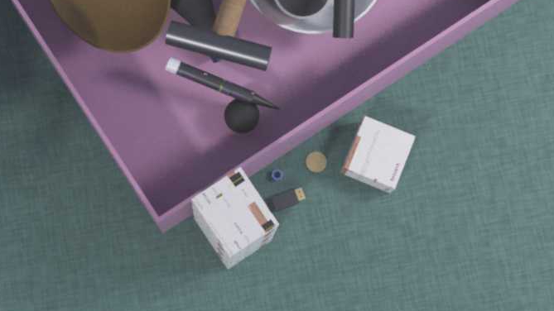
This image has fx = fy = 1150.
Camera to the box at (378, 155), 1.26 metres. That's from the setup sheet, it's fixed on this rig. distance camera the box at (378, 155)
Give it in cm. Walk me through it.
Depth = 126.0 cm (as stated)
There's nothing to calculate: the depth is 126.0 cm.
